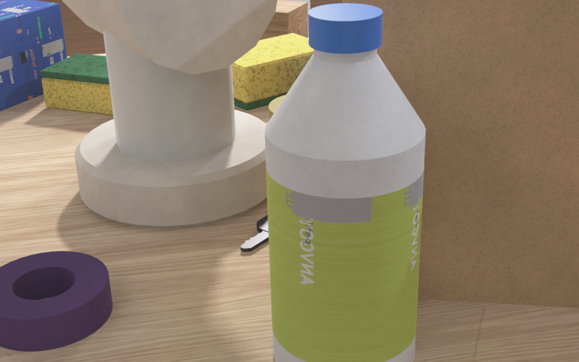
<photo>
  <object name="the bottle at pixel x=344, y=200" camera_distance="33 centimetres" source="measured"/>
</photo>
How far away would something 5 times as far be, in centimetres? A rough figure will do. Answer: It works out to 165 centimetres.
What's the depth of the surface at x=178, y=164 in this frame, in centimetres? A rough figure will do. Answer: The z-distance from the camera to the surface at x=178, y=164 is 52 centimetres.
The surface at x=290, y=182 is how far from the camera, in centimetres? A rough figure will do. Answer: The distance between the lens and the surface at x=290, y=182 is 34 centimetres.
